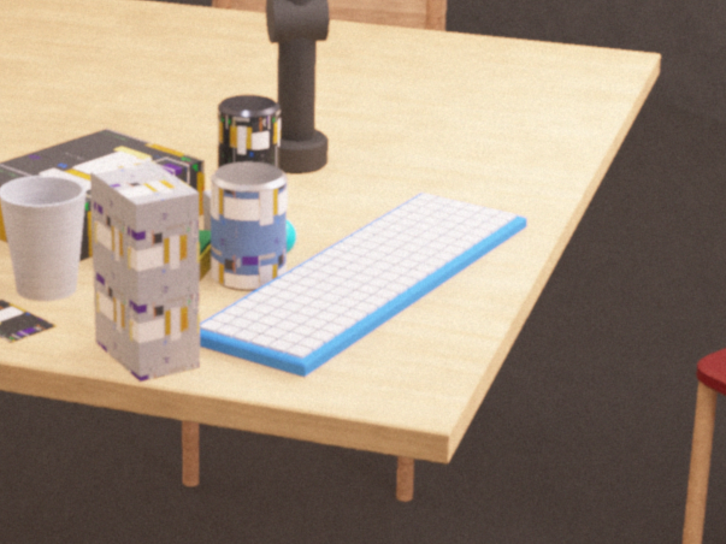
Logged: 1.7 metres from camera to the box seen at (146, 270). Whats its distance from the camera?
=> 1.7 metres
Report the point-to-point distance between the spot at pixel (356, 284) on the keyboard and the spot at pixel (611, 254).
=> ~2.73 metres
